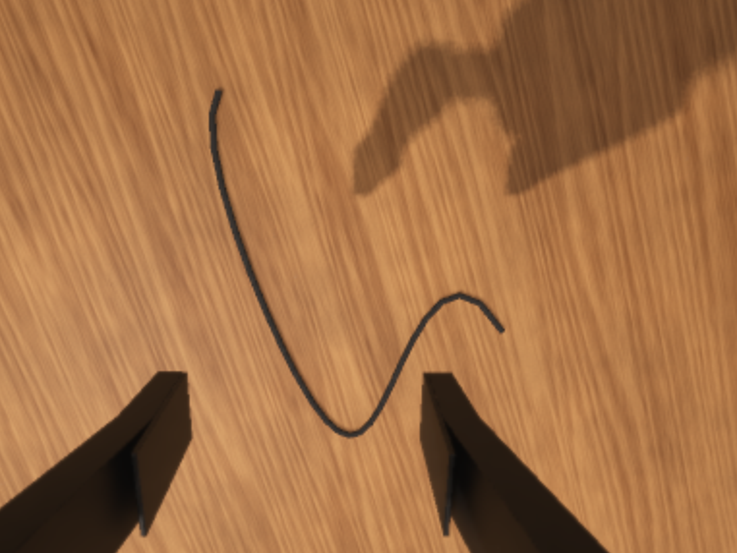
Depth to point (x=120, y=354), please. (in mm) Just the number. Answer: 314
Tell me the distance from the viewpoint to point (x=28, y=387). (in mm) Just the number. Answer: 313
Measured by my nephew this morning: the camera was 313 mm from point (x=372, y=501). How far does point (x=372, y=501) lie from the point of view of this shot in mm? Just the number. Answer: 313
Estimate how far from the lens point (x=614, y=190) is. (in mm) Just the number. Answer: 294
